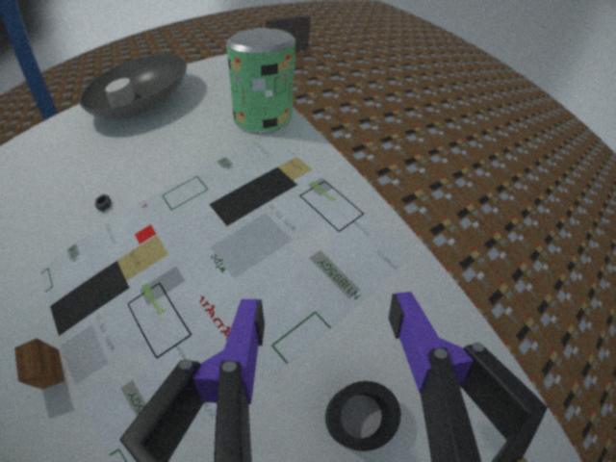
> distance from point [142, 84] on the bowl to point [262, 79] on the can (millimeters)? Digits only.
270
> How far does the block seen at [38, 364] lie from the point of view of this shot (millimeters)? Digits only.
150
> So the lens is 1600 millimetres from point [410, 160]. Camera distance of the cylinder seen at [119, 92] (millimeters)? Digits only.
326
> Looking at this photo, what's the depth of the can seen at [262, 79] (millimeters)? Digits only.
264
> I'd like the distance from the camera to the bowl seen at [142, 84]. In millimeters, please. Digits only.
379
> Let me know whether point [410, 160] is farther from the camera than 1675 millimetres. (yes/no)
No
